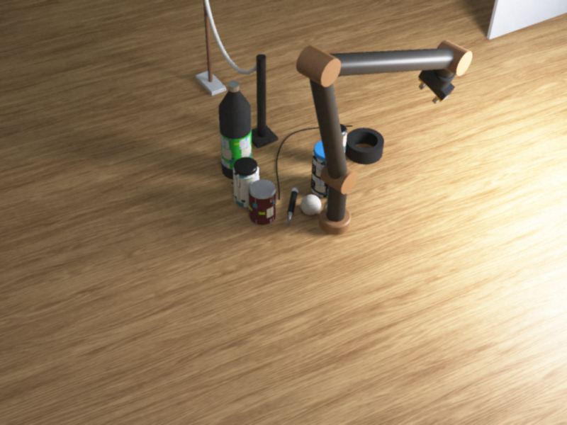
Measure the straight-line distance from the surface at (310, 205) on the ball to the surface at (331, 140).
Around 0.32 m.
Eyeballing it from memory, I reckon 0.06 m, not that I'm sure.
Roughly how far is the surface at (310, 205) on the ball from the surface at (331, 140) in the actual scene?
Around 0.32 m.
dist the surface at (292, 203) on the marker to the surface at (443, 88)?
Around 0.51 m.
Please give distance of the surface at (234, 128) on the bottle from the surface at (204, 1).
Around 0.47 m.
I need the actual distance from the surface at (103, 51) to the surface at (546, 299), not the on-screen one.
Around 1.67 m.
